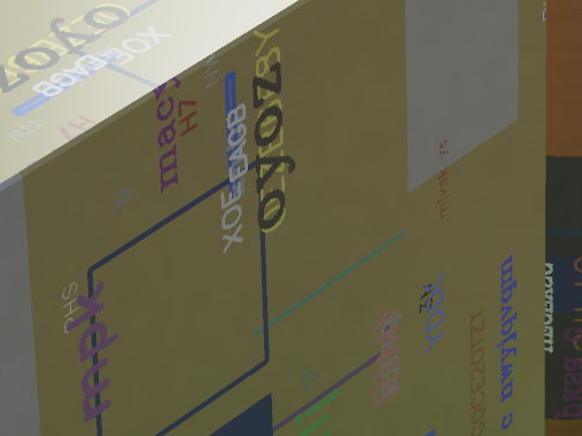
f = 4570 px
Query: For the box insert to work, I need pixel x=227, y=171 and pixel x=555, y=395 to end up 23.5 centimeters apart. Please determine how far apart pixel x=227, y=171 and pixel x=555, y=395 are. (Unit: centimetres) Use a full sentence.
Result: The Euclidean distance from pixel x=227, y=171 to pixel x=555, y=395 measures 21.3 centimeters.
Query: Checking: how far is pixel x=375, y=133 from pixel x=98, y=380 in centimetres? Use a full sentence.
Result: A string stretched from pixel x=375, y=133 to pixel x=98, y=380 would measure 8 centimeters.
